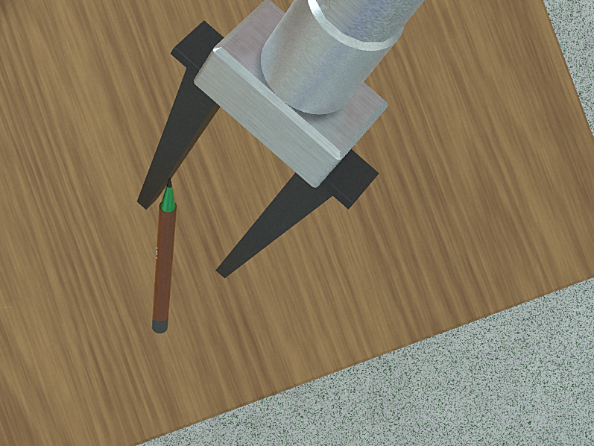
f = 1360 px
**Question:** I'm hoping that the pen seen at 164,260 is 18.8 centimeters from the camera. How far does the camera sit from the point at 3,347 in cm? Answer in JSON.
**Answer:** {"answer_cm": 86.4}

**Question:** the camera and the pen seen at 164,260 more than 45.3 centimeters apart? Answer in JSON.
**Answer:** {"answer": true}

